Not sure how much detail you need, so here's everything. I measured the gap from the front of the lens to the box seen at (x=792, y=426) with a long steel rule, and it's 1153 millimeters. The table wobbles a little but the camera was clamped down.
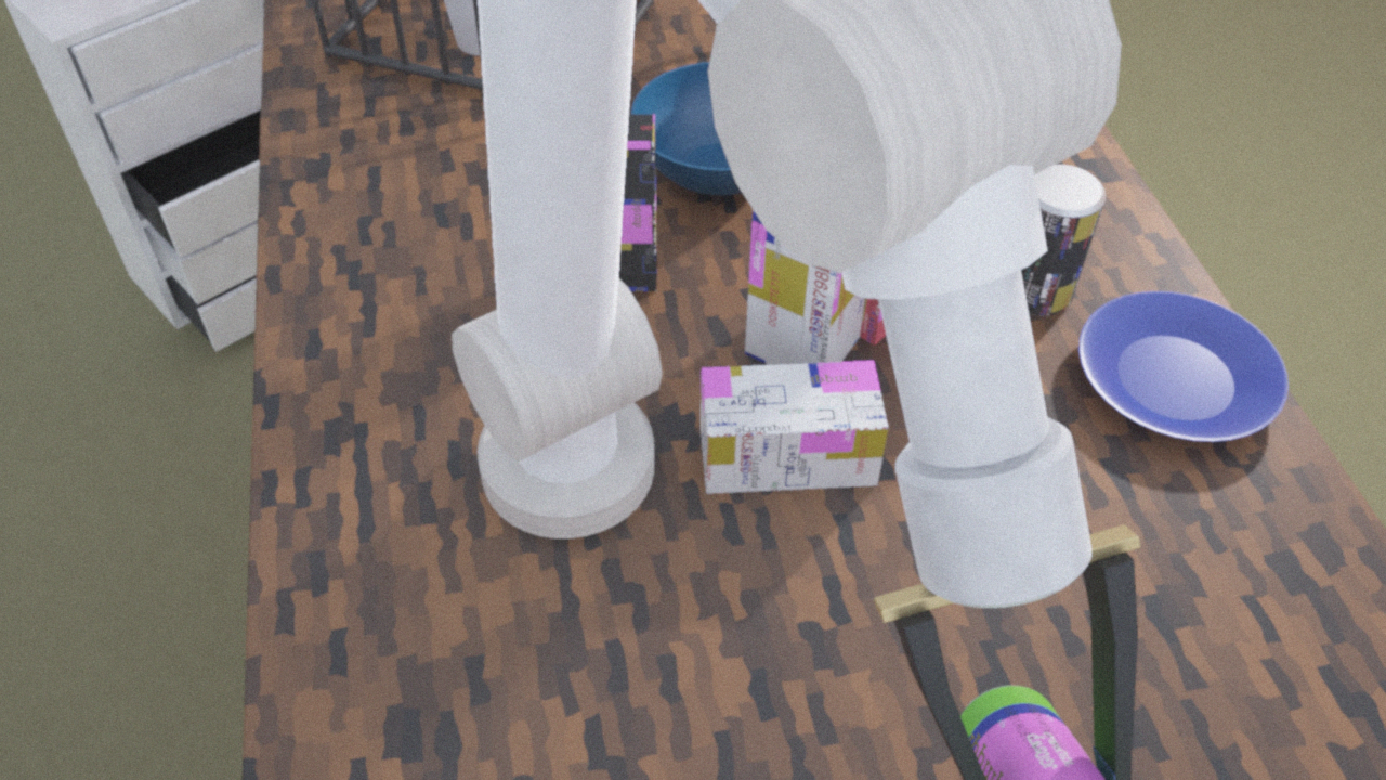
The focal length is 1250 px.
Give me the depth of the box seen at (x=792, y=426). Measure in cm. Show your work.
Distance = 115.3 cm (your figure)
No estimate is needed, so the answer is 115.3 cm.
